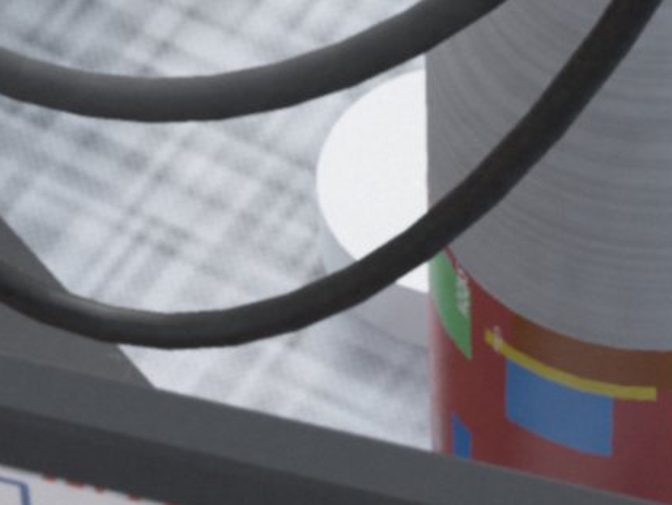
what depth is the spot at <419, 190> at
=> About 1.082 m.
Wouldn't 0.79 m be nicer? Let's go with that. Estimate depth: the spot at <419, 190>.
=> About 1.082 m.
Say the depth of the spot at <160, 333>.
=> About 0.838 m.
